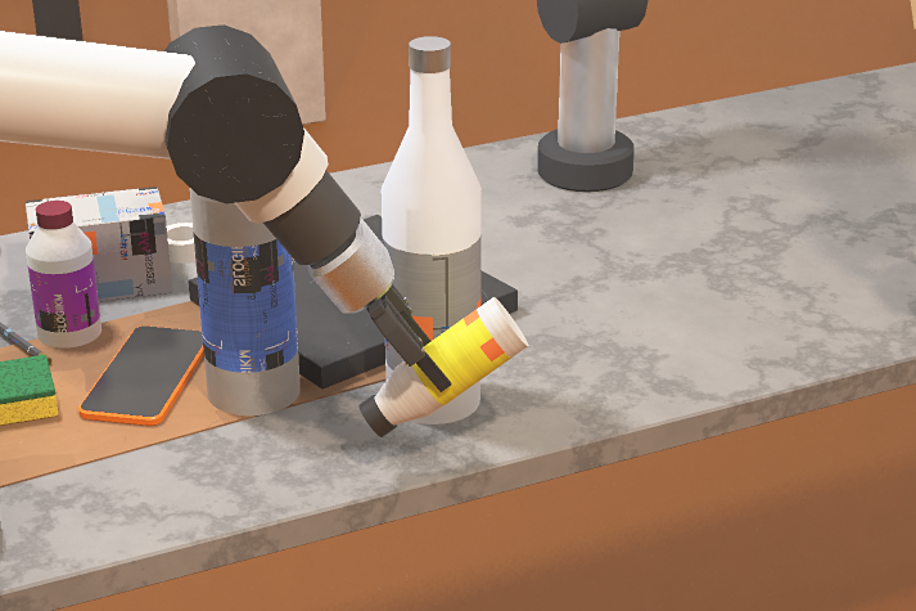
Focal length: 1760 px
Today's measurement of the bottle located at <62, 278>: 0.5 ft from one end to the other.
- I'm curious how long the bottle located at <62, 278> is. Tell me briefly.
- According to the information above, 0.5 ft.
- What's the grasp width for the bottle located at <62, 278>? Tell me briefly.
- 0.2 ft
